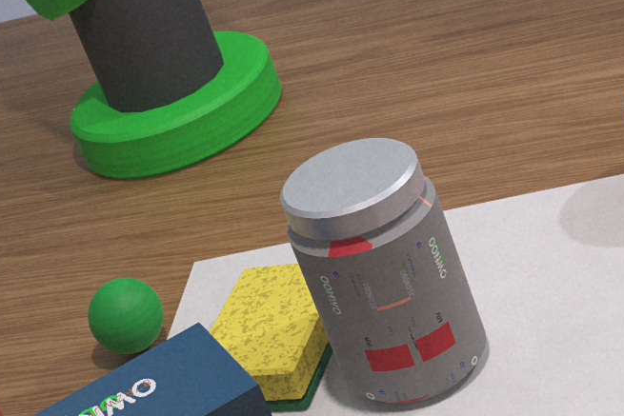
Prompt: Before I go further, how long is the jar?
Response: Approximately 11.7 cm.

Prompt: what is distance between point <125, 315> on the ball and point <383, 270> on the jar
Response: About 18 cm apart.

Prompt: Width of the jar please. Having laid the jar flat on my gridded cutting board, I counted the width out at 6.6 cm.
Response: 6.6 cm wide.

